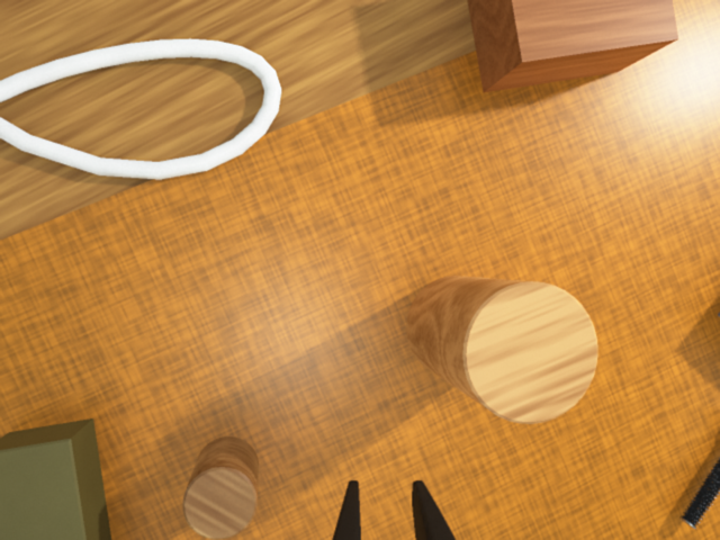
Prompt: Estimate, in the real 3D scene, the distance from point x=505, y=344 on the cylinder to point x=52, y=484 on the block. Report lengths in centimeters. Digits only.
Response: 16

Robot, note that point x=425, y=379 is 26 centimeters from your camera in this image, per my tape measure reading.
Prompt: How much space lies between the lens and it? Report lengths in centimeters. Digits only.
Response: 26

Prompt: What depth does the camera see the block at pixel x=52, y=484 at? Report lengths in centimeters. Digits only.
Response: 21.1

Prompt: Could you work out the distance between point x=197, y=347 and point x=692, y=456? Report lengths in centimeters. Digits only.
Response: 22.9

